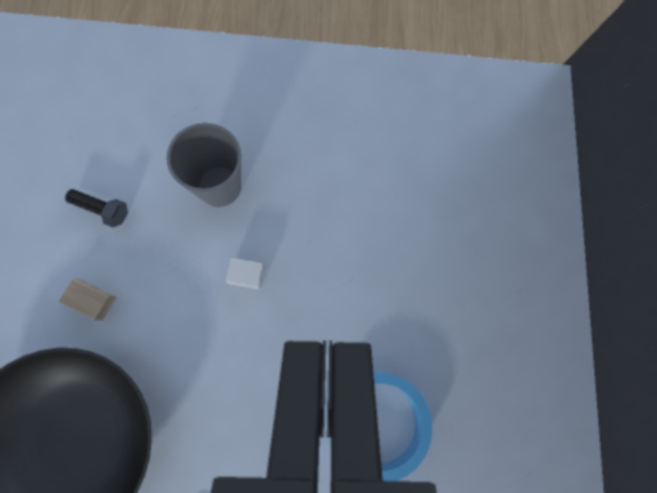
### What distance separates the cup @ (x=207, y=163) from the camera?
About 0.445 m

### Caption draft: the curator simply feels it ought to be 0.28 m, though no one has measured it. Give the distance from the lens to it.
About 0.445 m

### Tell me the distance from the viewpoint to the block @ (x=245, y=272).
About 0.417 m

